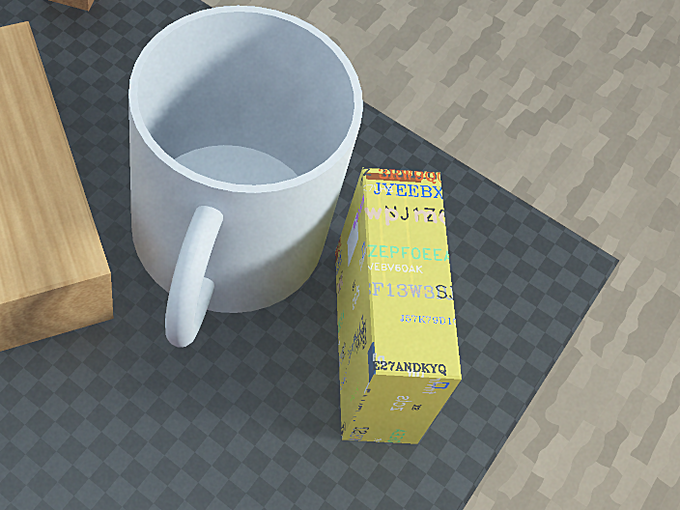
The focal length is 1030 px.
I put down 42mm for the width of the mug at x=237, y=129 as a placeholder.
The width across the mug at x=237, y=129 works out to 79mm.
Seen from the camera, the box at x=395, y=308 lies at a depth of 348mm.
